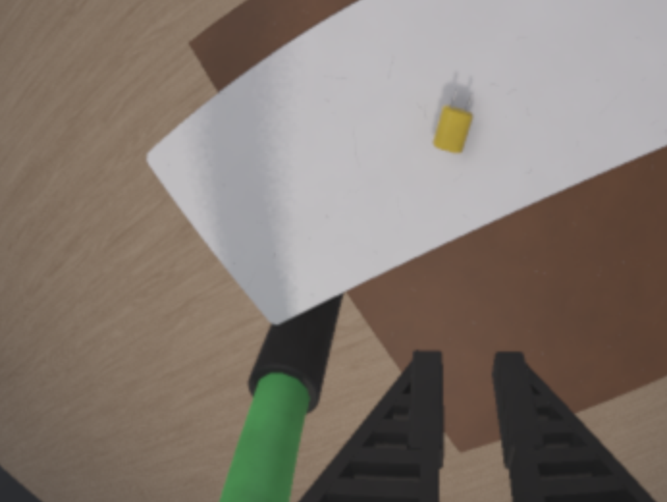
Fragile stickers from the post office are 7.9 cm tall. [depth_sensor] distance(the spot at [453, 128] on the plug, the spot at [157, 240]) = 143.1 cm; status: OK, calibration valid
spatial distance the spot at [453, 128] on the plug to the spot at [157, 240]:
143.1 cm
